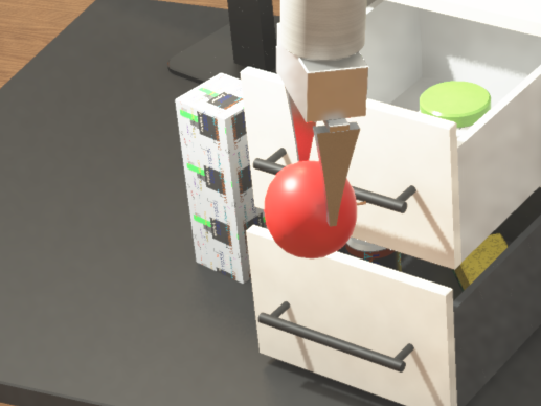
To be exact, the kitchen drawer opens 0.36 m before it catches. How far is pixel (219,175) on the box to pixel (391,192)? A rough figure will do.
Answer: 0.3 m
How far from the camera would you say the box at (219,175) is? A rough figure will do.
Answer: 2 m
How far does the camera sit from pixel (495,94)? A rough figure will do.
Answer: 2 m
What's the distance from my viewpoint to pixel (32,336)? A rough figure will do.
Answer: 2 m
